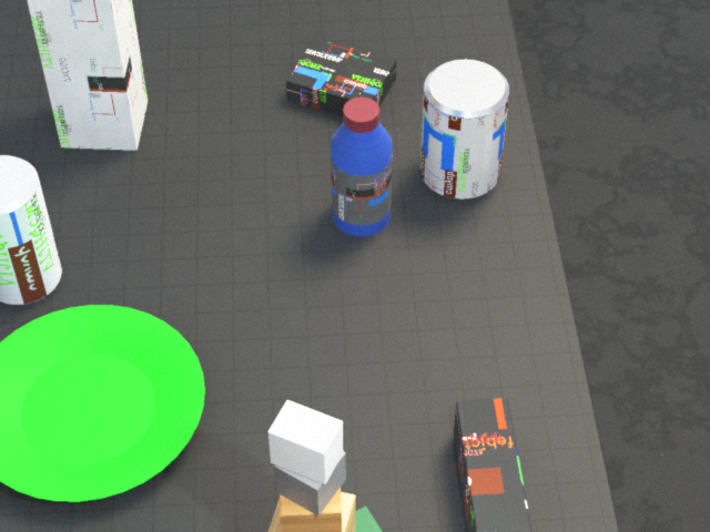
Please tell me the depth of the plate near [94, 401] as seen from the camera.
44.2 inches
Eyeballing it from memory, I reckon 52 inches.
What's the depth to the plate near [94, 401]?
44.2 inches
